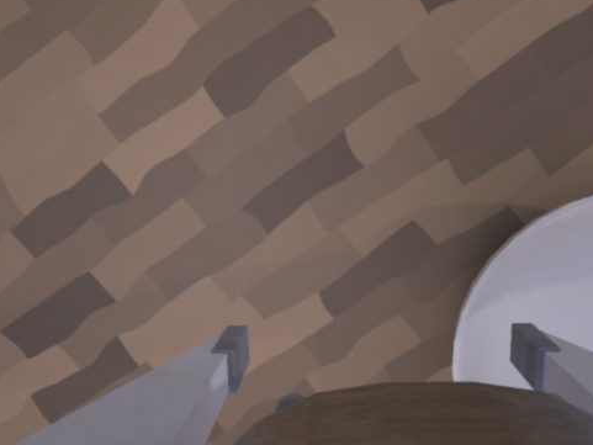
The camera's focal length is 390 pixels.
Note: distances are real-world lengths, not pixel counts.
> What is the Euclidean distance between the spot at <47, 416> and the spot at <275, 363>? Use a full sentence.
The segment joining the spot at <47, 416> and the spot at <275, 363> has a length of 6.4 in.
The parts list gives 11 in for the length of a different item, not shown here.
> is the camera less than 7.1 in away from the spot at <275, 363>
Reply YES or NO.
NO.
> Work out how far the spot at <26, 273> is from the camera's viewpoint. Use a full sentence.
The range from the camera to the spot at <26, 273> is 10.6 in.
